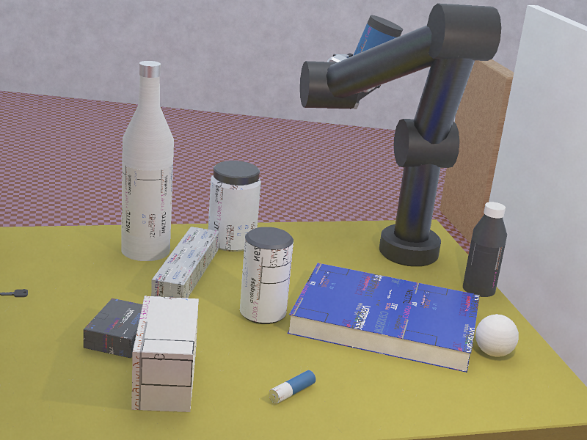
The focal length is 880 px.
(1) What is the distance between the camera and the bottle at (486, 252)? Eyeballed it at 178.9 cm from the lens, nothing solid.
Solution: 132.5 cm
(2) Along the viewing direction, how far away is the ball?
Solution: 116.9 cm
